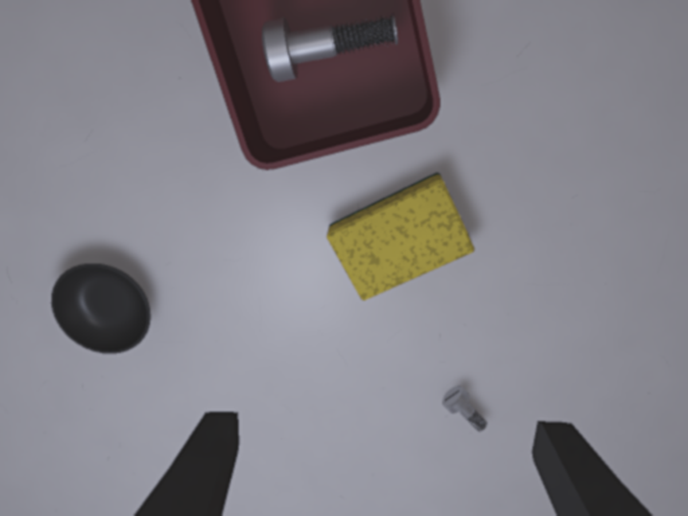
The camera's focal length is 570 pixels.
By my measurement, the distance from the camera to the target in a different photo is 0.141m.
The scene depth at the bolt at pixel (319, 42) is 0.362m.
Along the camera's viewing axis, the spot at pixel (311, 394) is 0.498m out.
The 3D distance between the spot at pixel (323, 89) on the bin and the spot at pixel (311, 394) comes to 0.257m.
